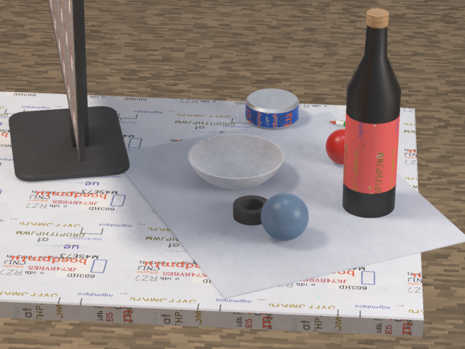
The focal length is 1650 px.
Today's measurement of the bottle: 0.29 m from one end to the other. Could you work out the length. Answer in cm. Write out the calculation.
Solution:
True span = 29.0 cm (as stated)
There's nothing to calculate: the length is 29.0 cm.
